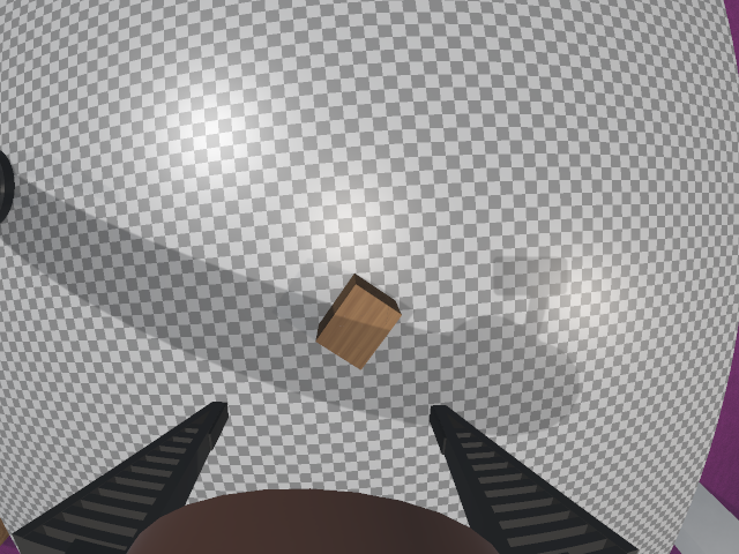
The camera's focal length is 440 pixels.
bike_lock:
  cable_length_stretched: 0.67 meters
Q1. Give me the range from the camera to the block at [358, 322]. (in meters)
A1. ~0.343 meters.

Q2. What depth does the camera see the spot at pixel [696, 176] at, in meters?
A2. ~0.382 meters.

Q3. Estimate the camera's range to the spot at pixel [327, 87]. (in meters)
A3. ~0.349 meters.

